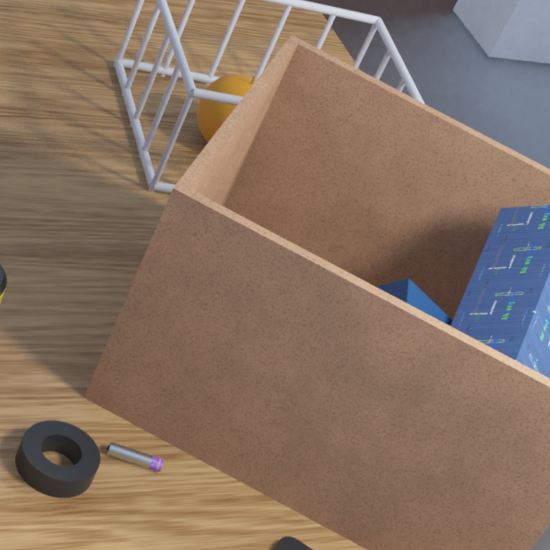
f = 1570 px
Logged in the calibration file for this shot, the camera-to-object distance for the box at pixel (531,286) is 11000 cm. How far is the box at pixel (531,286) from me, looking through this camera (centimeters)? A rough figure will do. It looks closer to 123 cm, so I'd double-check that 11000 cm.
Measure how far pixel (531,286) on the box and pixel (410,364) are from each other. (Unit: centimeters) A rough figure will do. About 14 cm
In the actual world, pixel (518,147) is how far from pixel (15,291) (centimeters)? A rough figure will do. About 269 cm
